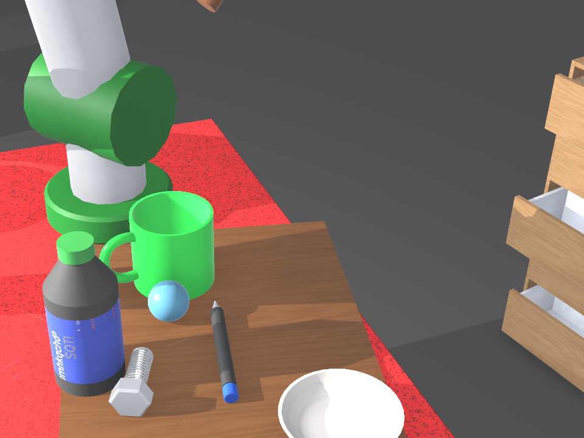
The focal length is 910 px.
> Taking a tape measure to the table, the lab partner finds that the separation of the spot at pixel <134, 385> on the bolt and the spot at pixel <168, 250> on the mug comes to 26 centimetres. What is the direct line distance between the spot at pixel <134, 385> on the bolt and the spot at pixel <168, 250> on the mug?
26 centimetres.
